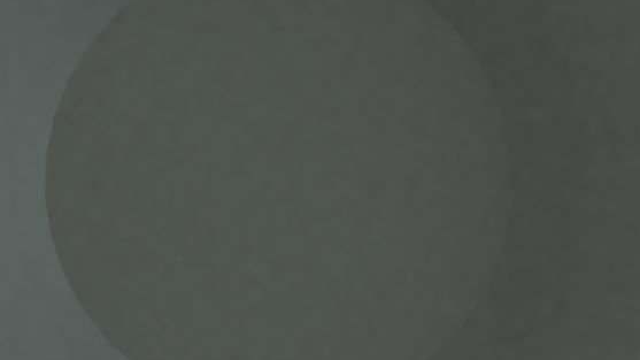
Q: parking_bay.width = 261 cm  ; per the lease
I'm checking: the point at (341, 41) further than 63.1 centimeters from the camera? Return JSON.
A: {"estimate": true}
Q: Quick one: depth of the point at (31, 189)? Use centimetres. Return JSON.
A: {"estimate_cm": 93.9}
